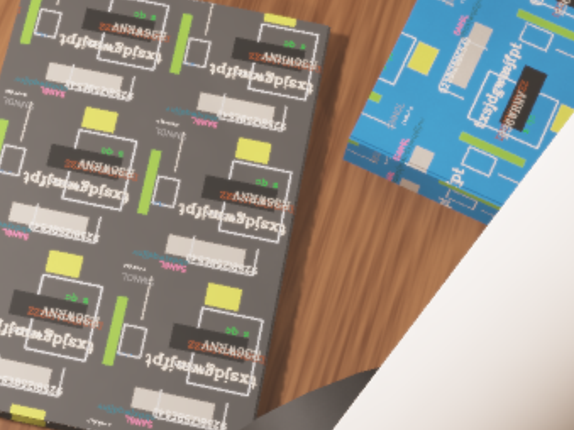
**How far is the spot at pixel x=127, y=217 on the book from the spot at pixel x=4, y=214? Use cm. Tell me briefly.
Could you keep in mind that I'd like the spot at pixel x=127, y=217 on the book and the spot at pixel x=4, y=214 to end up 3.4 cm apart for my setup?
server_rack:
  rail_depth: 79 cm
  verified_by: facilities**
approx 4.6 cm

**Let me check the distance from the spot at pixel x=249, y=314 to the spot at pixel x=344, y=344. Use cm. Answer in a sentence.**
That's roughly 3.8 cm.

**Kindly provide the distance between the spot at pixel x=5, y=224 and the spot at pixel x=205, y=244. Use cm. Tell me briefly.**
Close to 7.4 cm.

